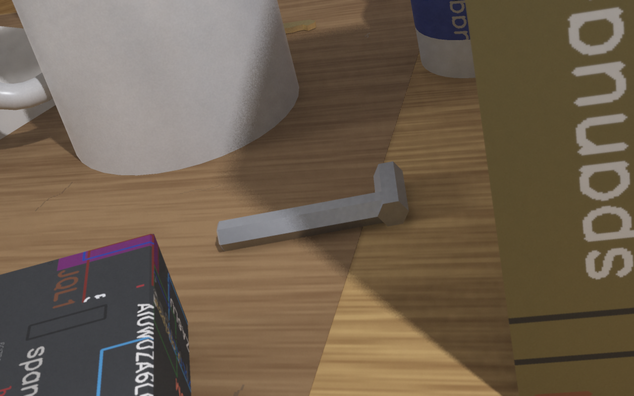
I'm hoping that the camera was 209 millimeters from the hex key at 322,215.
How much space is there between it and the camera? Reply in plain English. I'd estimate 254 millimeters.
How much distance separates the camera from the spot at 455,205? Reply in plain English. About 256 millimeters from the camera.
